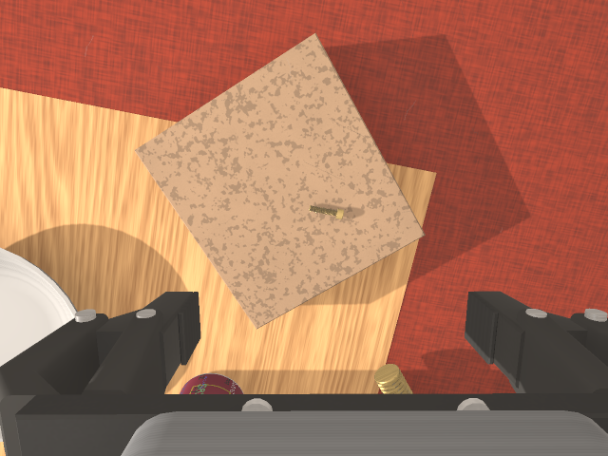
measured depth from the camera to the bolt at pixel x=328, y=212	23 centimetres
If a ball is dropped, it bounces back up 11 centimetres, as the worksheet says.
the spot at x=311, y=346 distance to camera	29.6 centimetres
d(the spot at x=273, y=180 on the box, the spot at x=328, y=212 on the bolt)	3.9 centimetres
